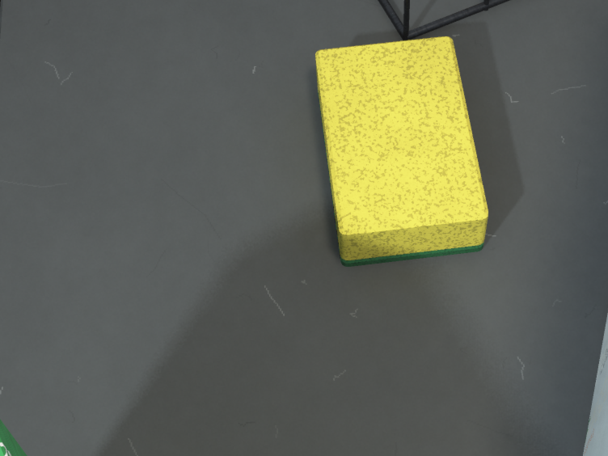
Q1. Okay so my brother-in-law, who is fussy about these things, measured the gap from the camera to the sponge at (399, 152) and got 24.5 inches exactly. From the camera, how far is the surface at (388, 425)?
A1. That's 23.3 inches.

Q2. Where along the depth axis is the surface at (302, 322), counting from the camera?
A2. 24.4 inches.

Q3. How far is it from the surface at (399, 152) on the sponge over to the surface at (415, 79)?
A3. It comes to 1.8 inches.

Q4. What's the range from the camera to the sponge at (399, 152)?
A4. Using the given value, 24.5 inches.

